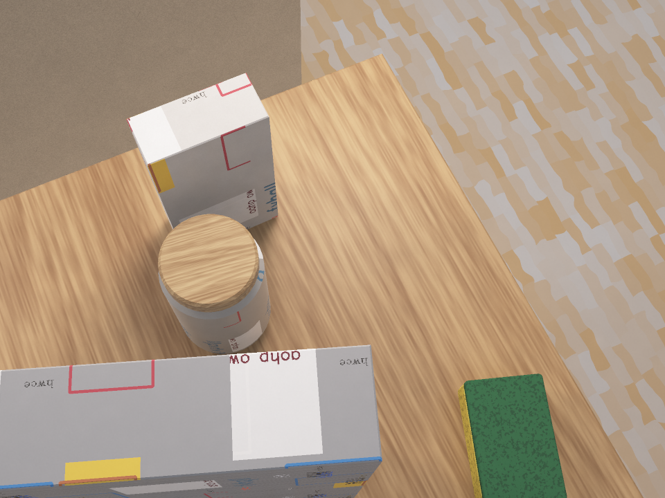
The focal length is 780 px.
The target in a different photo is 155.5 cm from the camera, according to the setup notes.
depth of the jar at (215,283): 51.9 cm
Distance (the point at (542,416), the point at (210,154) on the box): 31 cm
